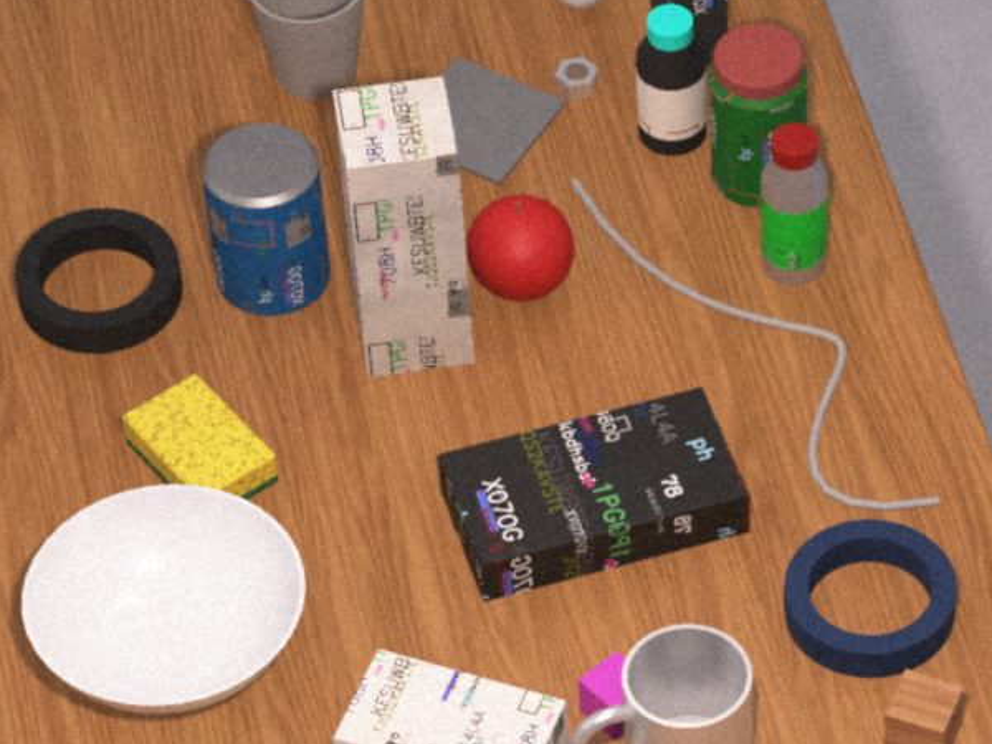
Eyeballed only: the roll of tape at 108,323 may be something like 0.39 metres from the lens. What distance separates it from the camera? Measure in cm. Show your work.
Physical size: about 10.3 cm
Edge pixels: (19, 294), (178, 267)
Size in the image = sqrt((178 - 19)^2 + (294 - 267)^2) = 161 px
Focal length: about 4610 px
Distance from the camera = focal length * physical size / size in the image = 4610 * 10.3 / 161 = 294.9 cm
